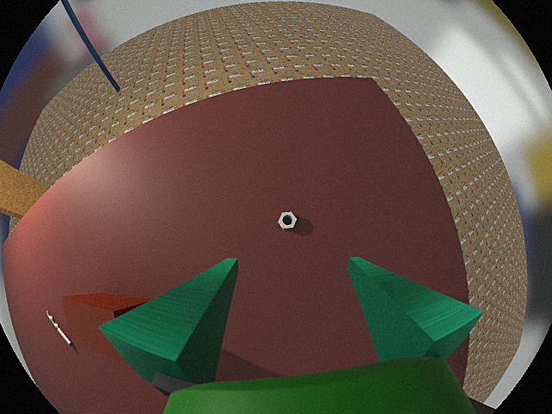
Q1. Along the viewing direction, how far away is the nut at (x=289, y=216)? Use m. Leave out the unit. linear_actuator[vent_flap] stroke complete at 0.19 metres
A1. 0.19

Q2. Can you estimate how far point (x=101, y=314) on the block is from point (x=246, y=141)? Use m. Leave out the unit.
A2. 0.246

